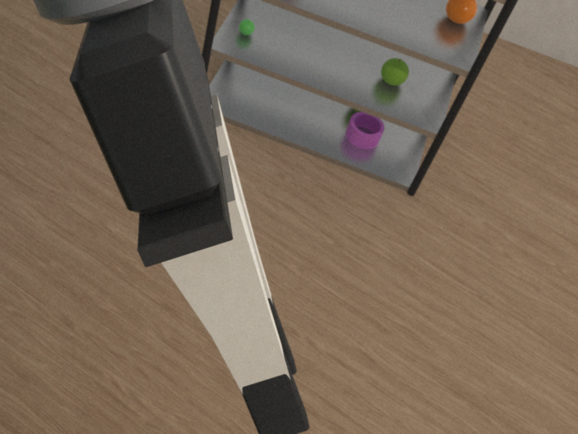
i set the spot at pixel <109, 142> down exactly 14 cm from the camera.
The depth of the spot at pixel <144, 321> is 128.6 cm.
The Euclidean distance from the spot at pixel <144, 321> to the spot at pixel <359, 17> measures 66 cm.
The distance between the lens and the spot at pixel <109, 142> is 14 cm.
